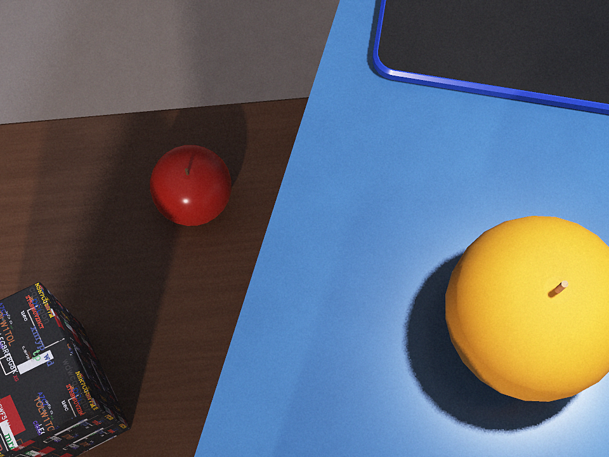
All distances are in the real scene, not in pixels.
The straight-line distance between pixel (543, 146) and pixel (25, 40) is 1.562 m.
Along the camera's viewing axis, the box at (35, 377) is 0.703 m out.
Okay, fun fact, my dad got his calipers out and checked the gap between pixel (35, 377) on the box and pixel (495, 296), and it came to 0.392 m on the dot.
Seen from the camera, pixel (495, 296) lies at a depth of 0.4 m.
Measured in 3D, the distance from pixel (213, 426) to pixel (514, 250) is 0.141 m.
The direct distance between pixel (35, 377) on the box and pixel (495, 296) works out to 0.392 m.
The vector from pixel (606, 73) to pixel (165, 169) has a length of 0.439 m.
